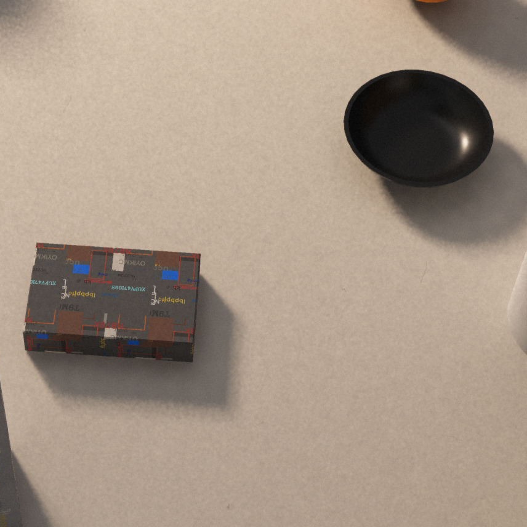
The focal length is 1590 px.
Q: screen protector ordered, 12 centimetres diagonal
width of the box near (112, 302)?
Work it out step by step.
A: Distance from the camera ~ 94.4 cm
Edges: (107, 356), (115, 248)
Size in the image = sqrt((115 - 107)**2 + (356 - 248)**2) = 108 px
Actual size = distance from the camera * size in the image / focal length = 94.4 * 108 / 1590 = 6.4 cm
